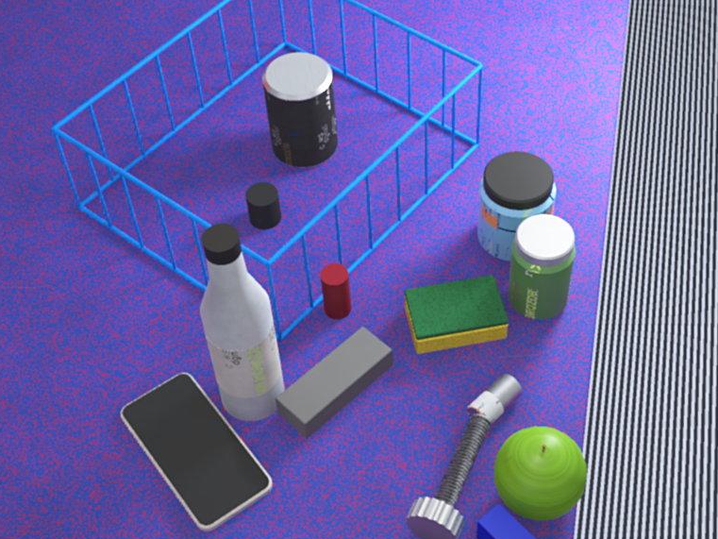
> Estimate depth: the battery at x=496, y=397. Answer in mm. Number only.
1090
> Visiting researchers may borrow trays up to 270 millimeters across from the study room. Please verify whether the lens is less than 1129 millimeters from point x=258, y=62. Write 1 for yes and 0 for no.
0
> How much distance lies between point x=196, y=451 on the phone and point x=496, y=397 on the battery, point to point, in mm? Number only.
278
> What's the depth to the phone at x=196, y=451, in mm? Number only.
1091
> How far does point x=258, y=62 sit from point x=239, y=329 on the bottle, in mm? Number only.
509
